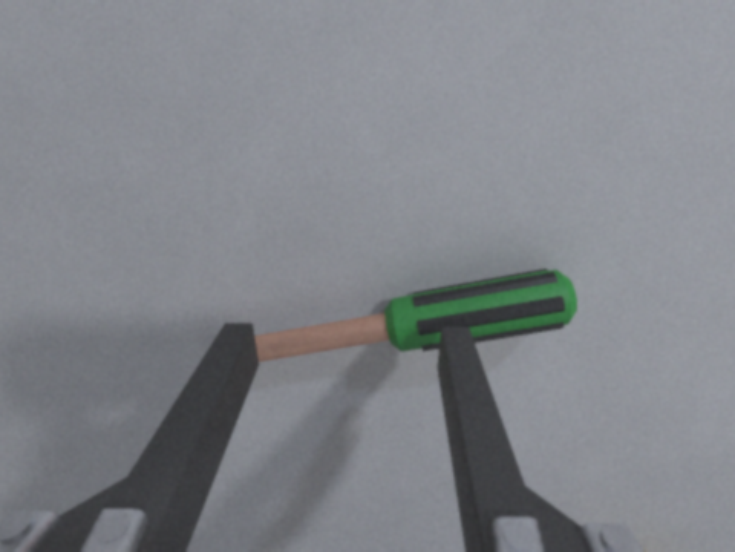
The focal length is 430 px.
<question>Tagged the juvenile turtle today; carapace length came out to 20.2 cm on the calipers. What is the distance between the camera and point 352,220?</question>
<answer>13.4 cm.</answer>
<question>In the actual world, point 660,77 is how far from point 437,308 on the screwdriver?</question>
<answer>8.7 cm.</answer>
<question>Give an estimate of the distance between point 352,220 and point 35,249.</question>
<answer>10.4 cm.</answer>
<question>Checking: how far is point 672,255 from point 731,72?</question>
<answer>5.4 cm.</answer>
